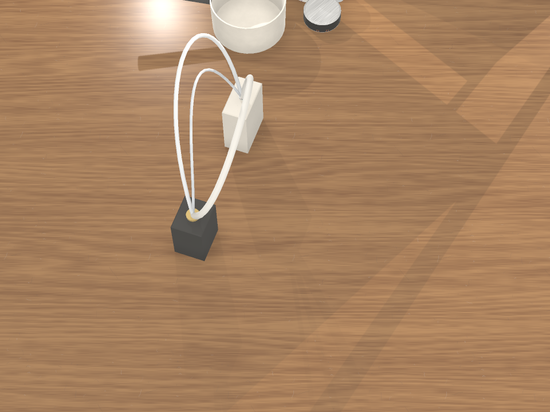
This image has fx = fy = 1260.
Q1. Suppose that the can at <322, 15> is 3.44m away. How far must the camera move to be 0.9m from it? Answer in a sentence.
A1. It works out to 2.54m.

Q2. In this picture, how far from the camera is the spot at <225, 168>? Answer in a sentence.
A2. Seen from the camera, the spot at <225, 168> lies at a depth of 2.95m.

